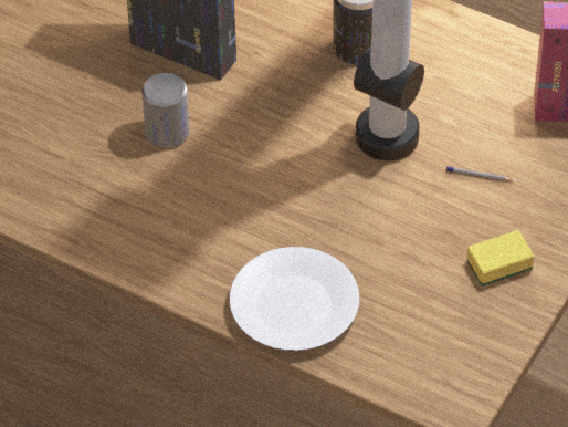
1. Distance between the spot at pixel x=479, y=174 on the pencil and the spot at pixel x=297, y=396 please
0.95 m.
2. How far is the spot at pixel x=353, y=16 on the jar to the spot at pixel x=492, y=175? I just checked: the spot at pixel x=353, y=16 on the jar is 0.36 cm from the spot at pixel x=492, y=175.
That 0.36 cm doesn't fit this picture. I'd estimate 0.36 m.
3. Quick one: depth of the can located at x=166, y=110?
3.85 m.
